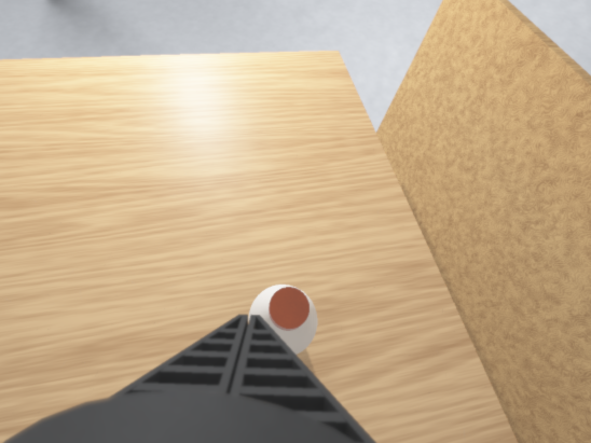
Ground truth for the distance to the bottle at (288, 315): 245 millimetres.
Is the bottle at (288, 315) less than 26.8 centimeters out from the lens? Yes.
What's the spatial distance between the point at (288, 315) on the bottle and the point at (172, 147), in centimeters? Roughly 55.8 centimeters.
